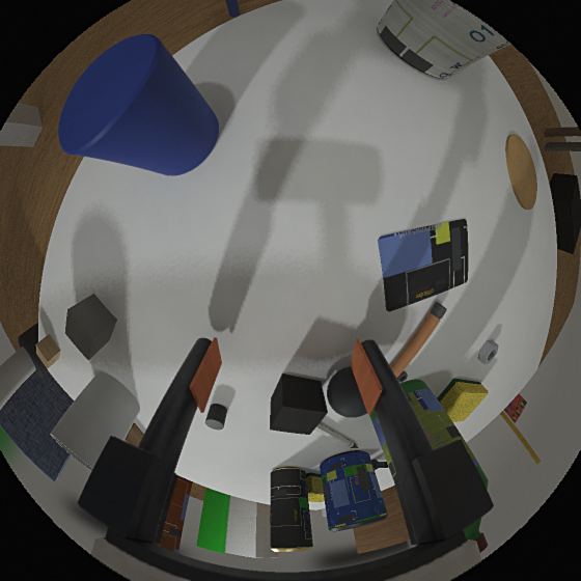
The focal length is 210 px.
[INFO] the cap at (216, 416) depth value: 148 mm
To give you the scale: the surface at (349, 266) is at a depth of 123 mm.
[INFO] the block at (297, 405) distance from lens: 124 mm
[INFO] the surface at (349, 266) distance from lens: 123 mm
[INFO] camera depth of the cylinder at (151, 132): 45 mm
